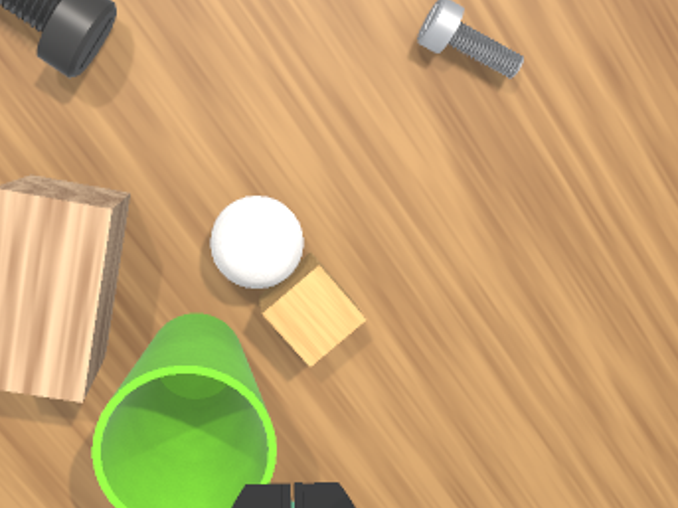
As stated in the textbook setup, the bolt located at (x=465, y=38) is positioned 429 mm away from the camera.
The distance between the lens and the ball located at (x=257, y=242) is 402 mm.
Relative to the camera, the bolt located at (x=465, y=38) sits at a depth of 429 mm.
